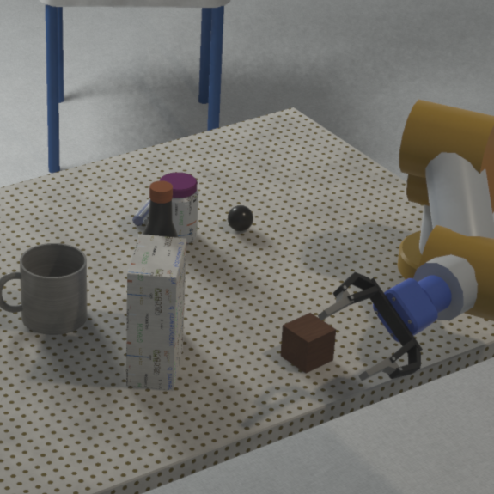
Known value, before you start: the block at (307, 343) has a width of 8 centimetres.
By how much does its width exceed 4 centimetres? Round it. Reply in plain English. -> That would be 4 centimetres.
